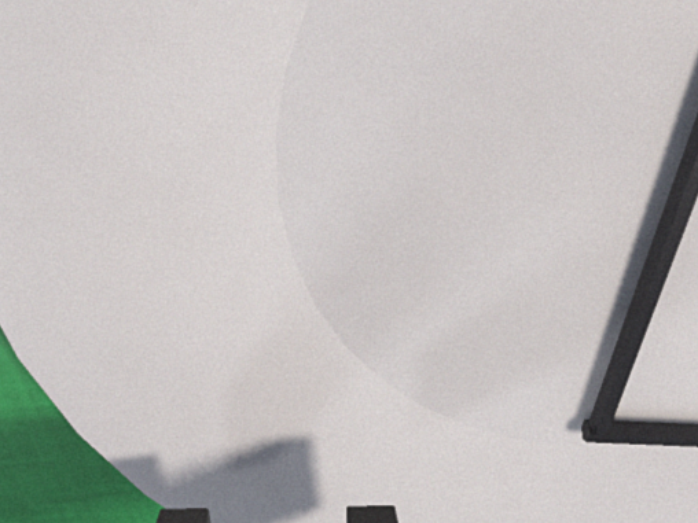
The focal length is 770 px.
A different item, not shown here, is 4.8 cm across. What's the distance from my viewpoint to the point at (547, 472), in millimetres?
It's roughly 166 mm from the lens.
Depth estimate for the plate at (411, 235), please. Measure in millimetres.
Roughly 134 mm.
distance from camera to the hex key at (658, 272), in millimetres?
Depth: 134 mm.
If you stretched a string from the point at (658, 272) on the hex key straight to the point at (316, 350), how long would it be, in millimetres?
I'd say 63 mm.
